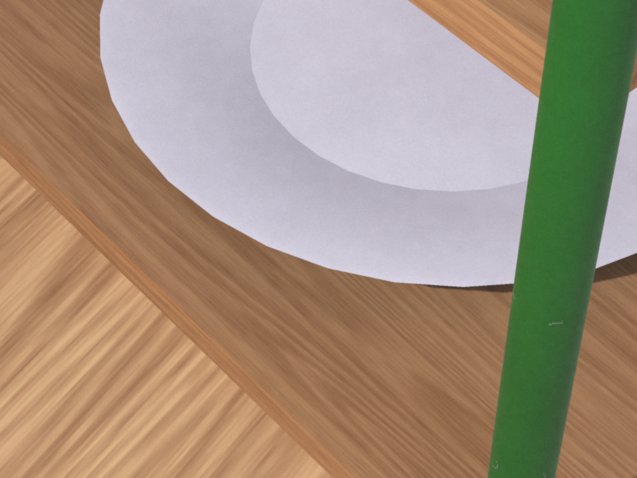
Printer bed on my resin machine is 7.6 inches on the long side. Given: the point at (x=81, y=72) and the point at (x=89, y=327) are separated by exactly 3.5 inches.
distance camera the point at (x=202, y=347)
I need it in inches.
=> 19.1 inches.
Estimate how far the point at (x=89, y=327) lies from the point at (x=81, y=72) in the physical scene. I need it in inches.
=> The answer is 3.5 inches.
